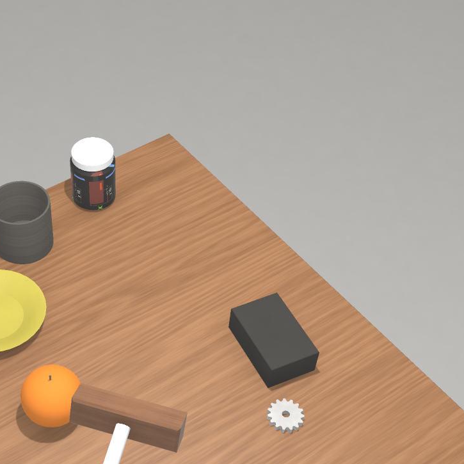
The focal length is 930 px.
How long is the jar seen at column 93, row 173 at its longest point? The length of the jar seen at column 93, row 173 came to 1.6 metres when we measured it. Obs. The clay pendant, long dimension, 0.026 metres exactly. Roughly 0.106 metres. The 1.6 metres figure must have the wrong number or unit.
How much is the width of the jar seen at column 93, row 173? About 0.064 metres
